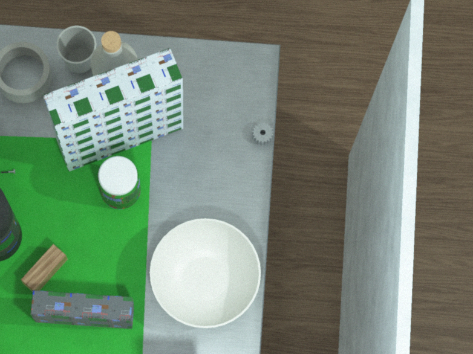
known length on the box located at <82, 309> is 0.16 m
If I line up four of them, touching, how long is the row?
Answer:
0.64 m
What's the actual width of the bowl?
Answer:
0.18 m
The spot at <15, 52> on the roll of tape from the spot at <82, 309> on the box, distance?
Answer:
0.47 m
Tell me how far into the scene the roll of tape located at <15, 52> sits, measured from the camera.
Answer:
2.72 m
